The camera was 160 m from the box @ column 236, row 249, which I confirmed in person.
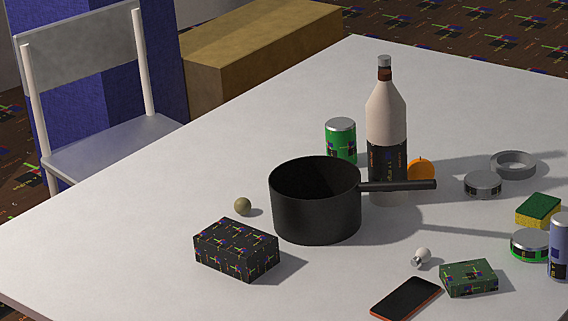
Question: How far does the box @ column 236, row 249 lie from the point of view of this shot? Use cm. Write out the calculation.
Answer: 160 m can't be right, so I'll go by the picture.
Actual span ~ 17.6 cm
Edges: (196, 234), (274, 265)
Span in the image = sqrt((274 - 196)**2 + (265 - 234)**2) = 84 px
Focal length ~ 1010 px
Depth = focal length * actual span / span in the image = 1010 * 17.6 / 84 = 211.6 cm
